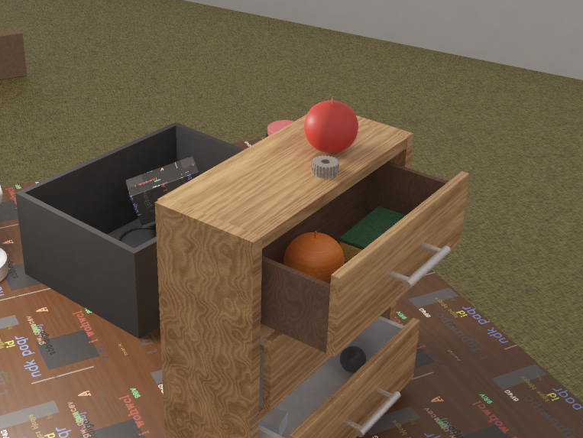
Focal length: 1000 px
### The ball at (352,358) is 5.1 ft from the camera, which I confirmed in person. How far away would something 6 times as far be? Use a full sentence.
That comes to 30.6 ft.

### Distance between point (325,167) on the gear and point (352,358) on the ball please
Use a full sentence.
As the crow flies, point (325,167) on the gear to point (352,358) on the ball is 1.3 ft.

